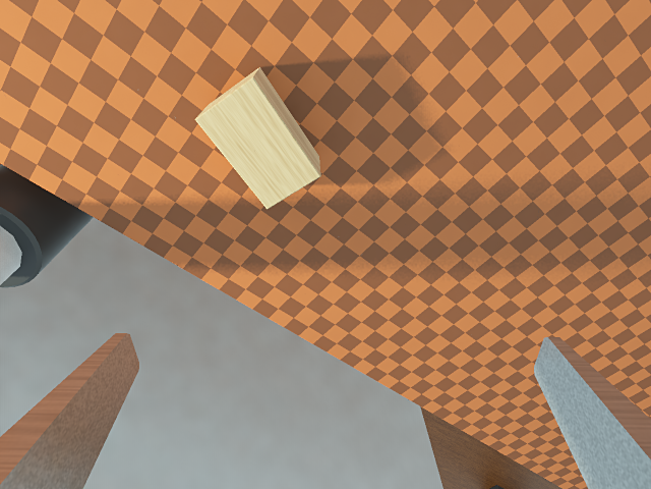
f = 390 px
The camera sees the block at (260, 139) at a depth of 0.265 m.
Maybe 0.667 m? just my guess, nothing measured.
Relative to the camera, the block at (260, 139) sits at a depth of 0.265 m.
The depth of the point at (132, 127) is 0.301 m.
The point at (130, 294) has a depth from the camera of 0.763 m.
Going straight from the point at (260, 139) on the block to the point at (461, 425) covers 0.458 m.
